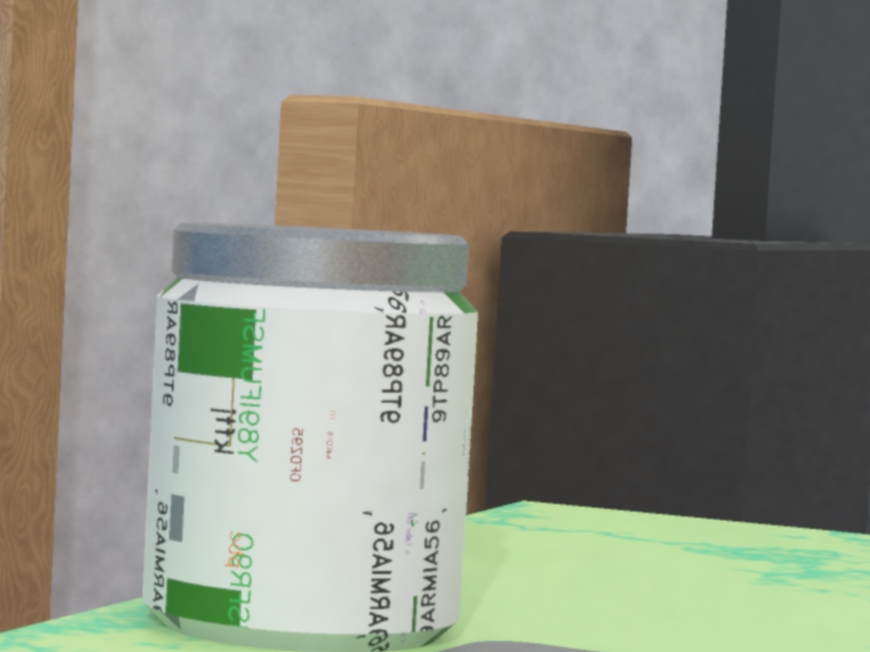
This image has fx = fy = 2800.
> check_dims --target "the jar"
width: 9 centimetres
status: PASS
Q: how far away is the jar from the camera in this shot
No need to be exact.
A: 76 centimetres
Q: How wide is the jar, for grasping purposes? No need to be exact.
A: 9 centimetres
